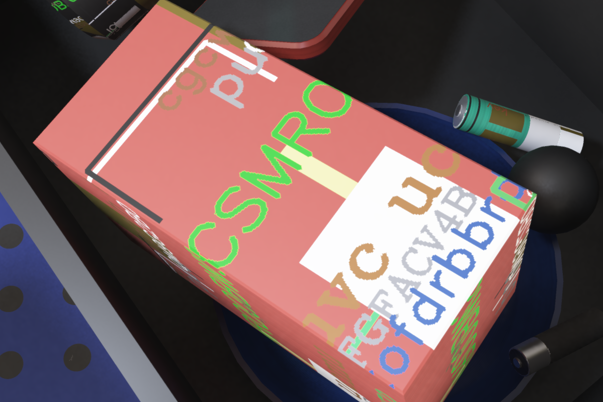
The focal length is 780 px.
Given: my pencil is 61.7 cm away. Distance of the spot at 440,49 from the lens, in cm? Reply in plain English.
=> The spot at 440,49 is at a depth of 47 cm.
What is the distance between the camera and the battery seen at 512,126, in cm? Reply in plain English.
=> The camera depth at the battery seen at 512,126 is 39.3 cm.
